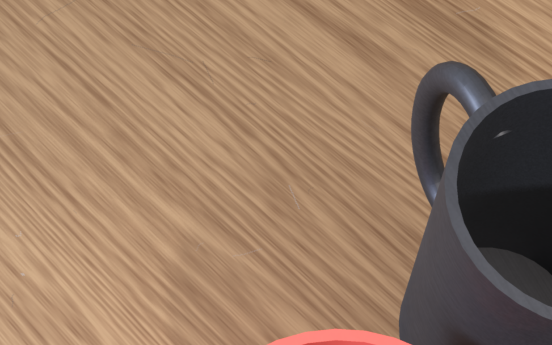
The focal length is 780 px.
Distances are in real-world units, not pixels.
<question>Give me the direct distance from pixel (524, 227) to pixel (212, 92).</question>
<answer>~0.144 meters</answer>
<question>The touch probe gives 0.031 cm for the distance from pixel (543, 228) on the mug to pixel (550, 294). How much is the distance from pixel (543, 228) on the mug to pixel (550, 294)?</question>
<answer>0.031 cm can't be right. It looks like about 0.031 meters.</answer>
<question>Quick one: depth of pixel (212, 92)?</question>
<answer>~0.34 meters</answer>
